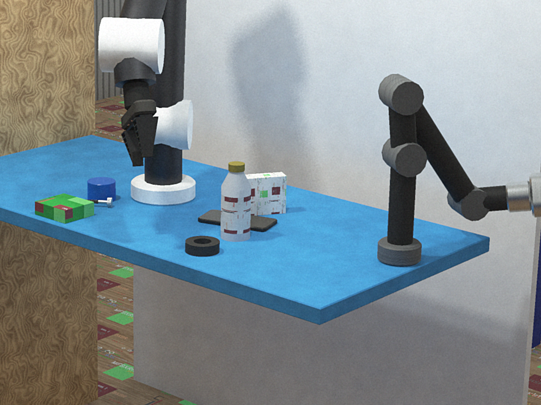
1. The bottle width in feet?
I'd say 0.2 feet.
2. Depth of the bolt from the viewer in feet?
Around 9.5 feet.
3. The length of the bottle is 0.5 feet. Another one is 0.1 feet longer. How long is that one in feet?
That would be 0.6 feet.
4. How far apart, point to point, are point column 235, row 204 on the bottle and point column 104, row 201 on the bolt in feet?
Straight line: 1.1 feet.
